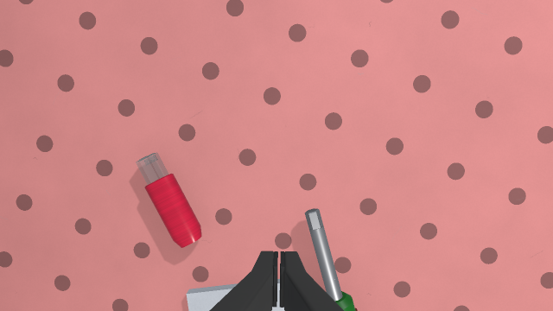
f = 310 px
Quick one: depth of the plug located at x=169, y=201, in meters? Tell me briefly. I'd say 0.179 m.
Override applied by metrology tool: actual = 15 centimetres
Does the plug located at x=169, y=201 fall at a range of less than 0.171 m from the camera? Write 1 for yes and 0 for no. 1
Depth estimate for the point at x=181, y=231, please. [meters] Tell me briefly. The depth is 0.151 m.
